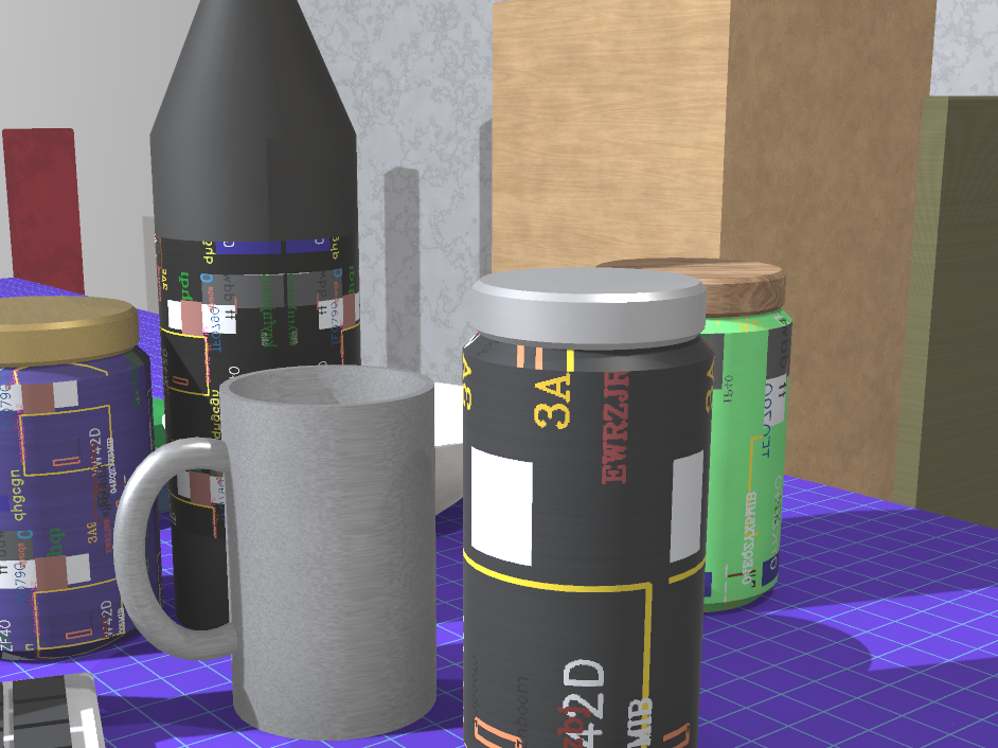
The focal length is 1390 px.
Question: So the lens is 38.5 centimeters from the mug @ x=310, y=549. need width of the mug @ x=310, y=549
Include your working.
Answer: Depth ~ 38.5 cm (as stated)
Opposite edges: (113, 553), (434, 551)
Size in pixels = sqrt((434 - 113)**2 + (553 - 551)**2) = 321 px
Physical size = depth * size in pixels / focal length = 38.5 * 321 / 1390 = 8.9 cm
